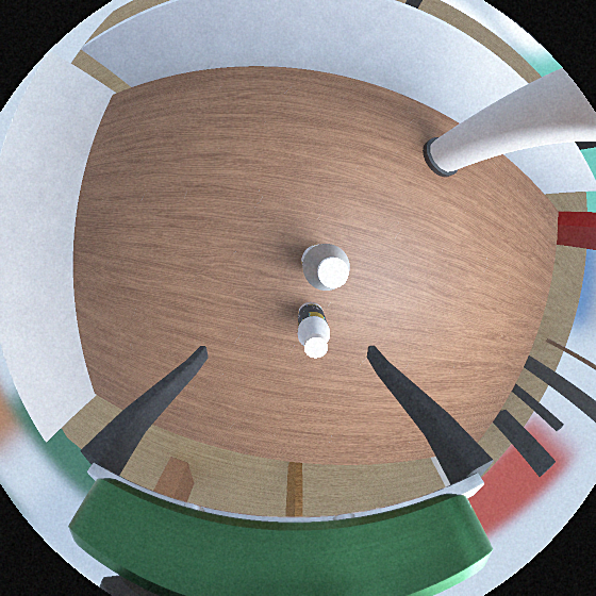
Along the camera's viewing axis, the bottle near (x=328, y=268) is 210 millimeters out.
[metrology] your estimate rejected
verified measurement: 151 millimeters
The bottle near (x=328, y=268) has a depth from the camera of 151 millimeters.
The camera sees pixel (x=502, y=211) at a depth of 253 millimeters.
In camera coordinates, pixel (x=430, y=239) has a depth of 272 millimeters.
